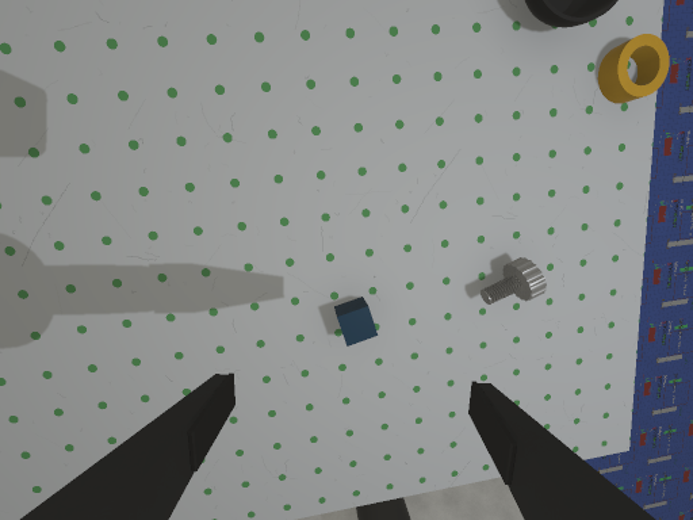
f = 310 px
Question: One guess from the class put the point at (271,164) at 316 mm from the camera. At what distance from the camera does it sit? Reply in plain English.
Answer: Relative to the camera, the point at (271,164) sits at a depth of 267 mm.

